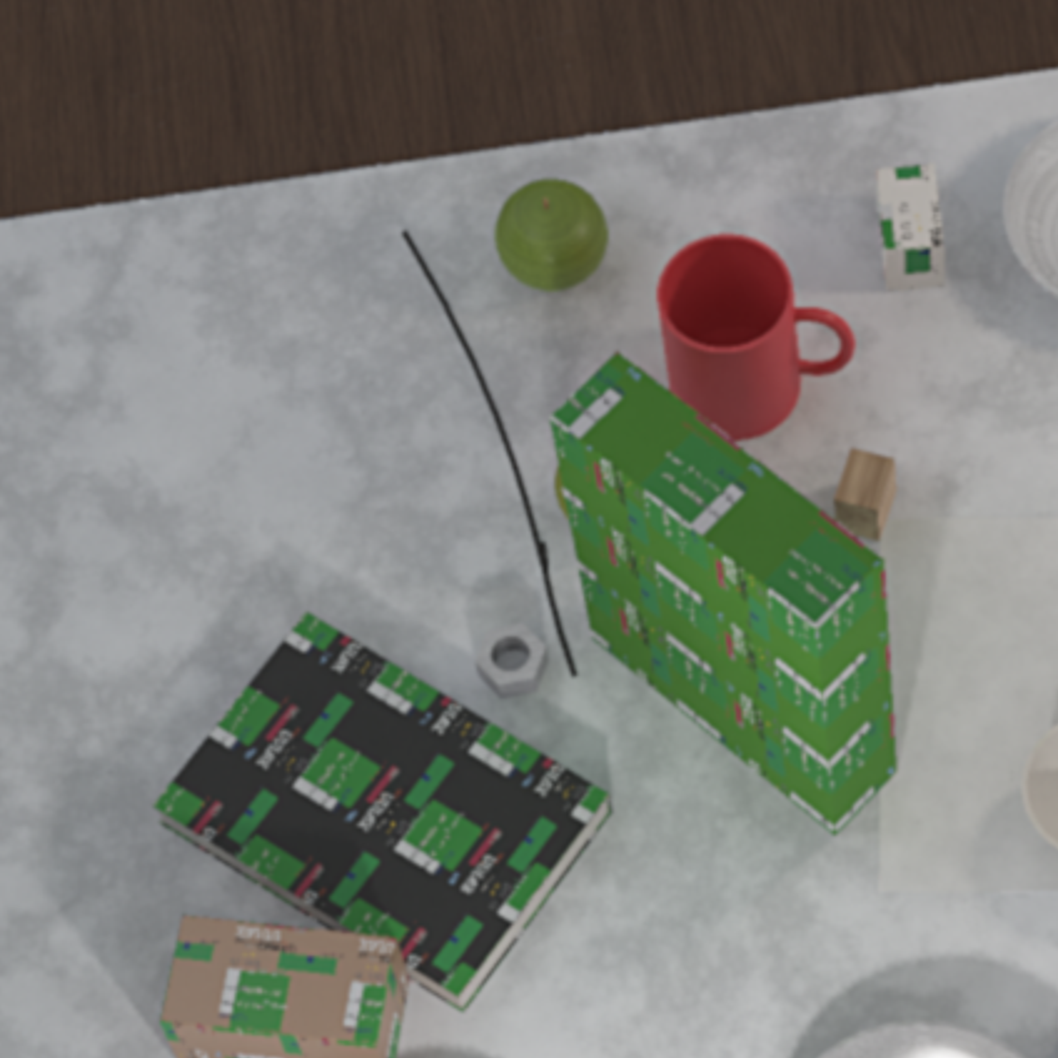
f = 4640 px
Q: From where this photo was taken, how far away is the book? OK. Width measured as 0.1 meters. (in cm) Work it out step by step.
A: Physical span = 10.0 cm (as stated)
Edge pixels: (314, 917), (451, 699)
Apparent span = sqrt((451 - 314)^2 + (917 - 699)^2) = 257 px
Depth = focal length * physical span / apparent span = 4640 * 10.0 / 257 = 180.5 cm
